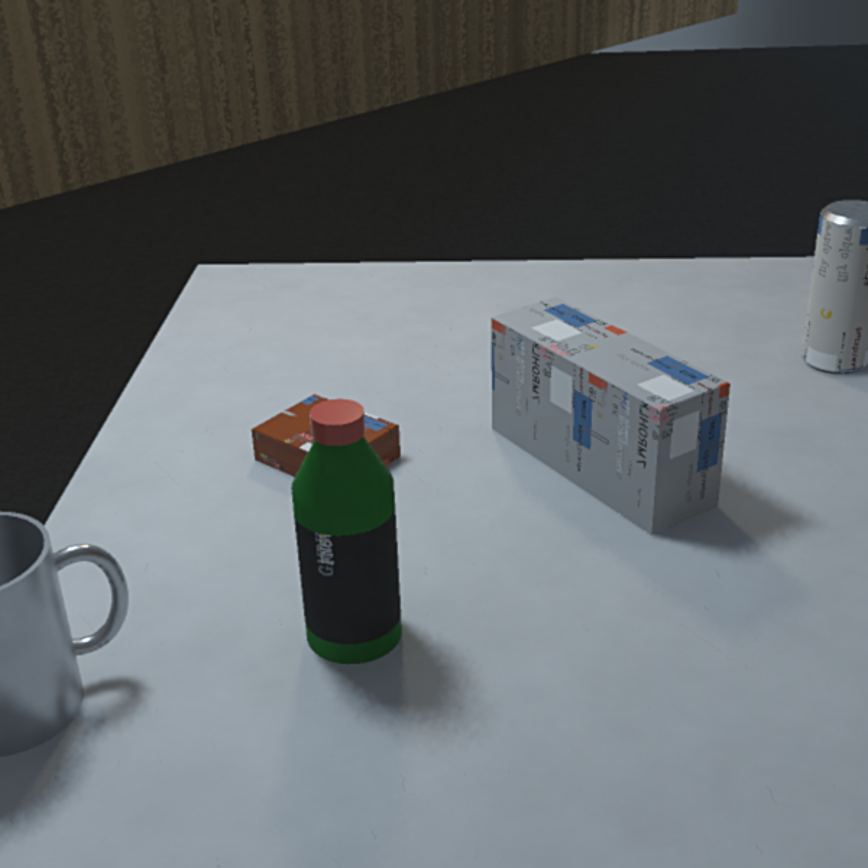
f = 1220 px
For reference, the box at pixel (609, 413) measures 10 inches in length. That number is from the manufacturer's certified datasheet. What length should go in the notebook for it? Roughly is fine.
10 inches
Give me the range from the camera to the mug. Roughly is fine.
33 inches
